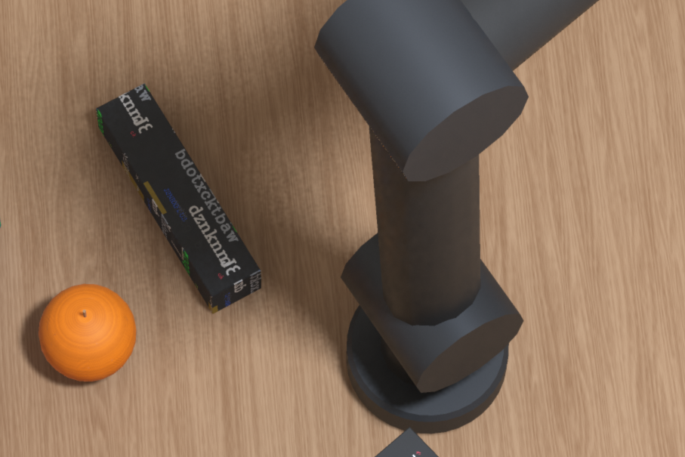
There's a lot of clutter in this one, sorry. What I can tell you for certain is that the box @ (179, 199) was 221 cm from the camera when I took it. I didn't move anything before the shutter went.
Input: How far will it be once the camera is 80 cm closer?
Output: 141 cm
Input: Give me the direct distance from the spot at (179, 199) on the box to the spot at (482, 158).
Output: 20 cm
